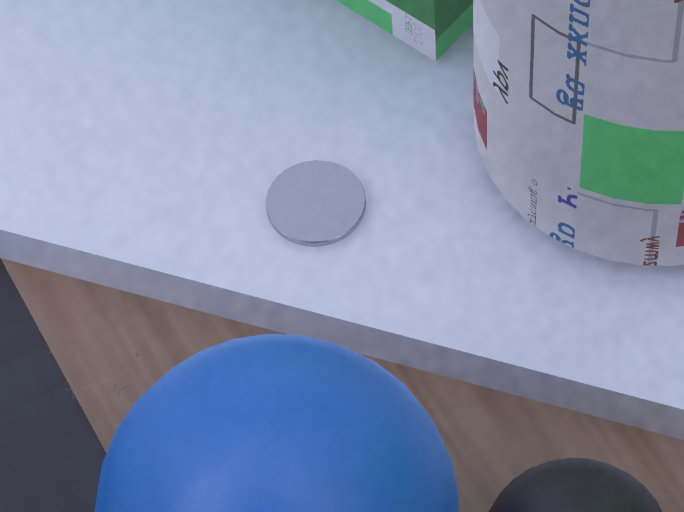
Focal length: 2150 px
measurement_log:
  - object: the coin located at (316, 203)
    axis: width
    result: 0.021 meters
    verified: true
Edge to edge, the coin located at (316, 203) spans 0.021 meters.
